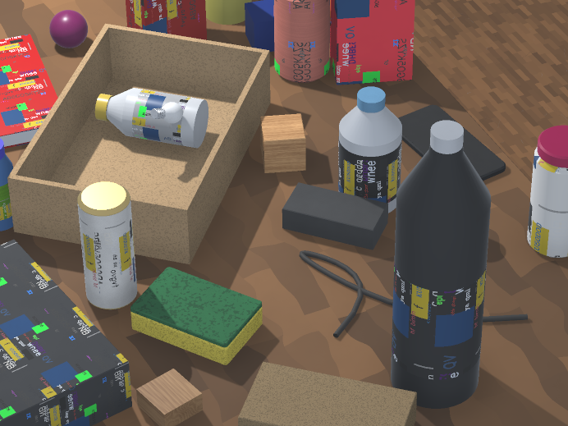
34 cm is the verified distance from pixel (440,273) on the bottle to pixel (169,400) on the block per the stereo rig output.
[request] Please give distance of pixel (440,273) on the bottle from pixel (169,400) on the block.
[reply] 34 cm
